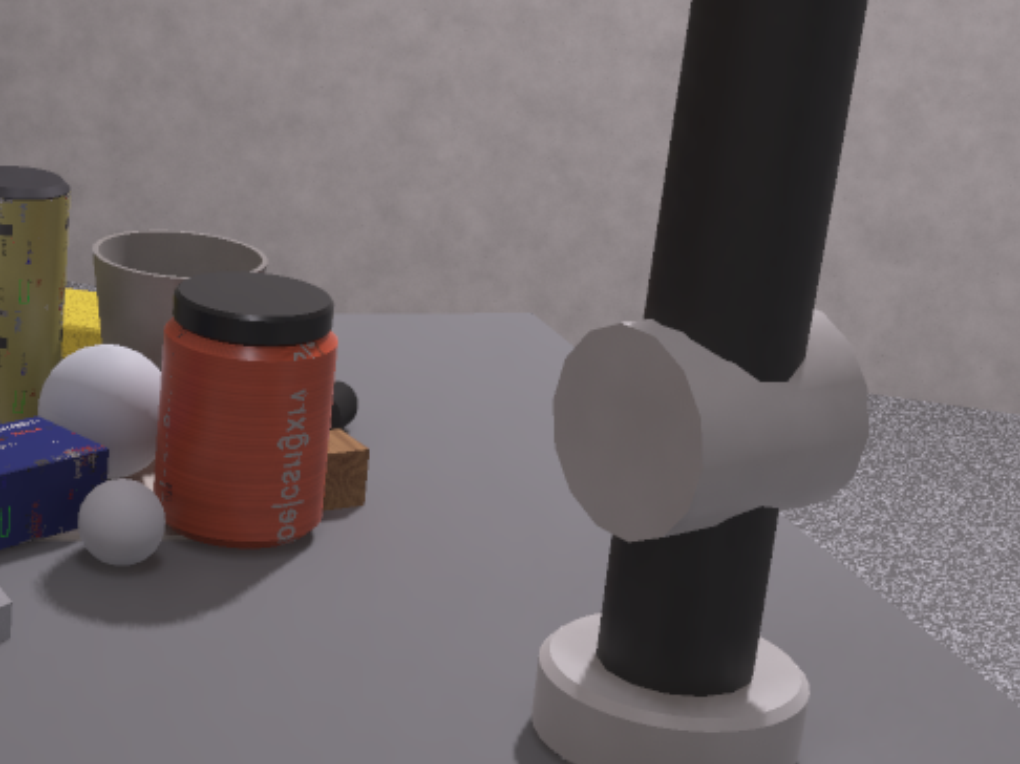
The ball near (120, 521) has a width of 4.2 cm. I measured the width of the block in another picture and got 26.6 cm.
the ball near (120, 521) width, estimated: 4.2 cm
